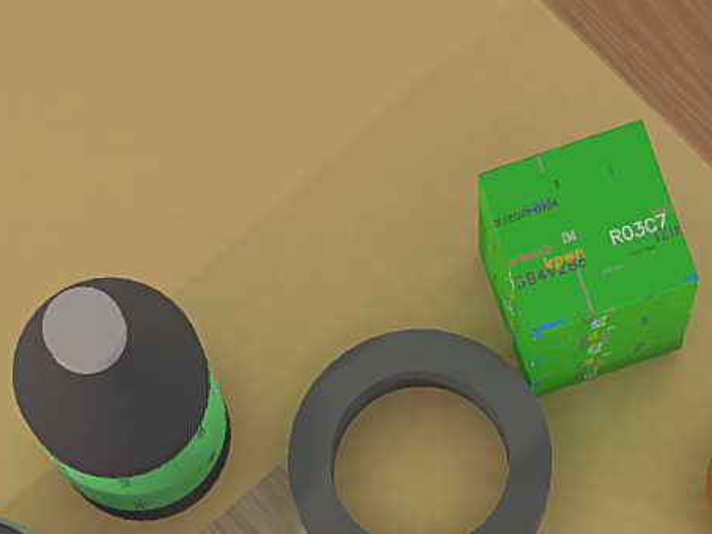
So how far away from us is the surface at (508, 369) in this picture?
Around 1.95m
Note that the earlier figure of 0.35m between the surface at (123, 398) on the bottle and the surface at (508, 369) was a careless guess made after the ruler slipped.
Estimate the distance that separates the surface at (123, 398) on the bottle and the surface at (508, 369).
Around 0.24m
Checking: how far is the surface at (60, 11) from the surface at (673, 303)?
Around 0.34m
